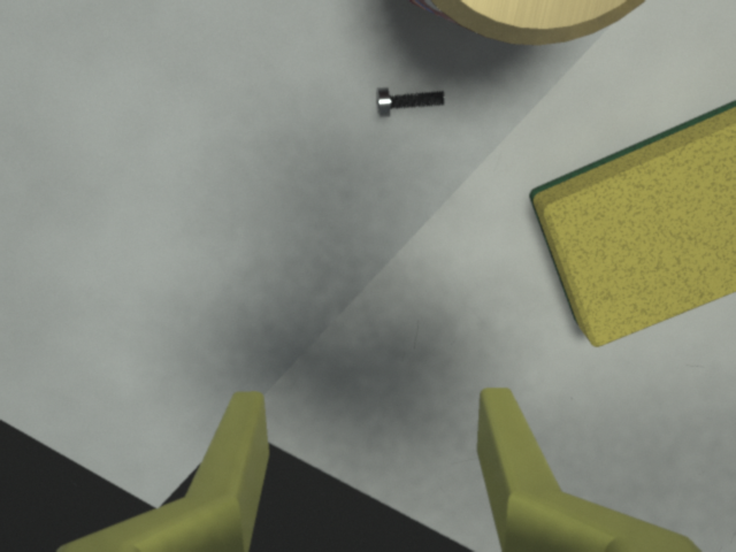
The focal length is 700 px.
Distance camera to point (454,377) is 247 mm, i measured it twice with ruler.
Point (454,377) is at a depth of 247 mm.
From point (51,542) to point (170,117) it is 1197 mm.
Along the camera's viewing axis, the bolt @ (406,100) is 199 mm out.
